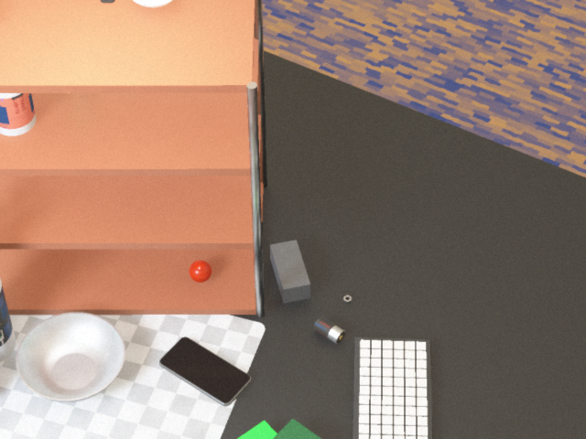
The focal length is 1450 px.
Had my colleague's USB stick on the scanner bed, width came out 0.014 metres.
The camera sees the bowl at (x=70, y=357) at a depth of 2.46 metres.
